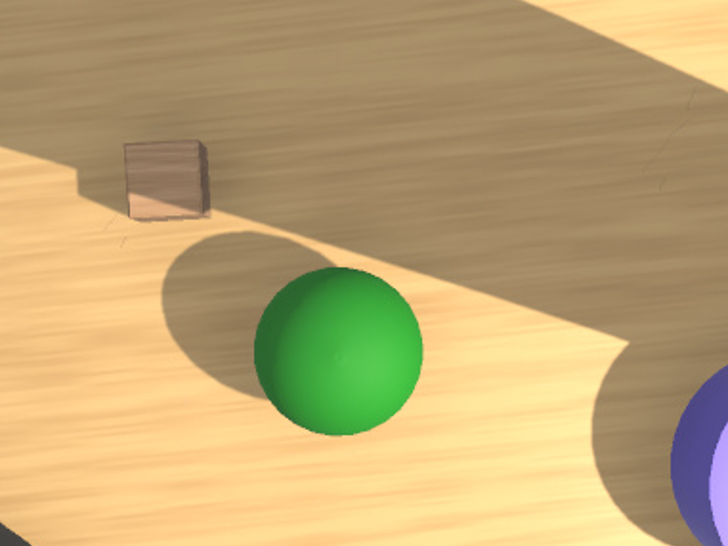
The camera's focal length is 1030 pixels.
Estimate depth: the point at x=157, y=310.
44.6cm from the camera.
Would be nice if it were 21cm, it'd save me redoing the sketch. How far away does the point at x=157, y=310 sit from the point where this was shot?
Depth: 44.6cm.
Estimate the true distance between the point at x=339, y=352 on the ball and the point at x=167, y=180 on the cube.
Somewhere around 10.4cm.
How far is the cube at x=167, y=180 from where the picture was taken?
Roughly 41.7cm.
